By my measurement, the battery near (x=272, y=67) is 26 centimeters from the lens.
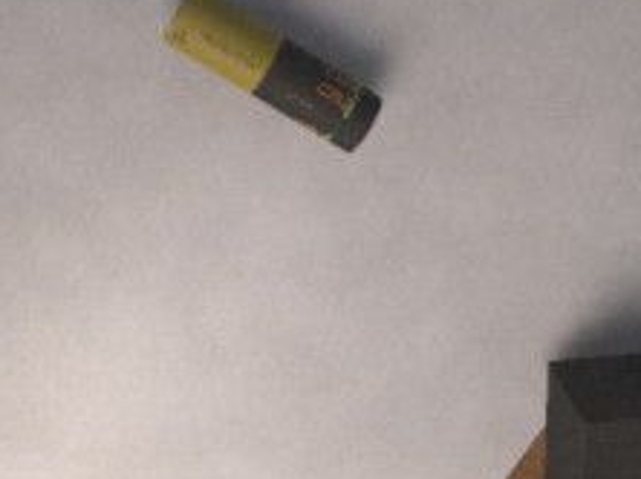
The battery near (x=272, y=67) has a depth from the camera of 26 centimeters.
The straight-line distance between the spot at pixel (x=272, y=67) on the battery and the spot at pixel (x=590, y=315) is 14 centimeters.
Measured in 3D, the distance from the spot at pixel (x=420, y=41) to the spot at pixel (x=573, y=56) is 5 centimeters.
